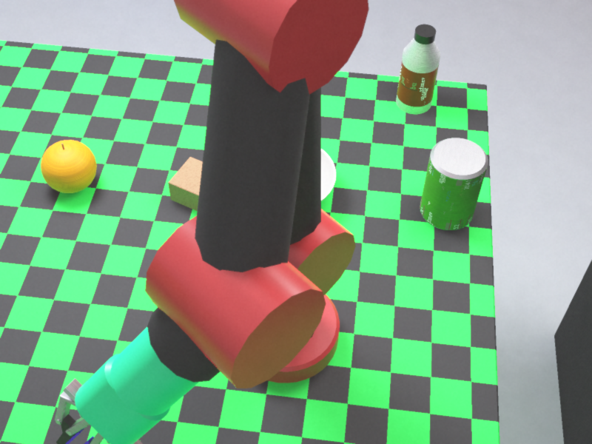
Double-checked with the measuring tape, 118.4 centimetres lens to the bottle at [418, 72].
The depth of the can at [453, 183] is 102.8 centimetres.
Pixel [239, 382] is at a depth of 62.5 centimetres.
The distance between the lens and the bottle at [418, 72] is 118.4 centimetres.
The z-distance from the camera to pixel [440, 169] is 102.7 centimetres.
